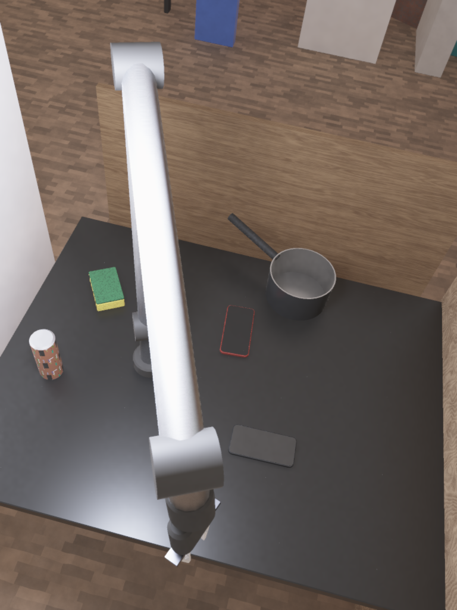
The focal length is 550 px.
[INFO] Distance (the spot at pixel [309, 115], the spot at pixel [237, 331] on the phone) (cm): 215
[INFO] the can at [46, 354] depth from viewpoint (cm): 117
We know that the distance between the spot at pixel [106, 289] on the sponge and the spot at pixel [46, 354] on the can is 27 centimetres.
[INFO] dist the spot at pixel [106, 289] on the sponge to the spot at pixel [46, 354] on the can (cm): 27
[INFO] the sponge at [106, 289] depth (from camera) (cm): 138
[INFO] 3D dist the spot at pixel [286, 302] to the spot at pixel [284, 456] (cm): 38
